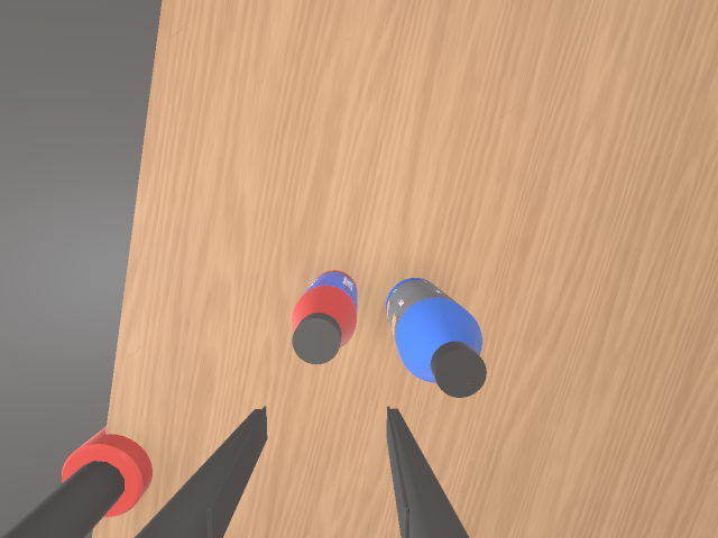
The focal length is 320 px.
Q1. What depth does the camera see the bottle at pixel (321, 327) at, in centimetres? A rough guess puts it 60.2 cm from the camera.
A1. 19.9 cm

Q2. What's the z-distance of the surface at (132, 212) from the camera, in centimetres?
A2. 105.9 cm

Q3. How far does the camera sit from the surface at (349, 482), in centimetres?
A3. 37.6 cm

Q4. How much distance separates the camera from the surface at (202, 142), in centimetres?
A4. 32.6 cm

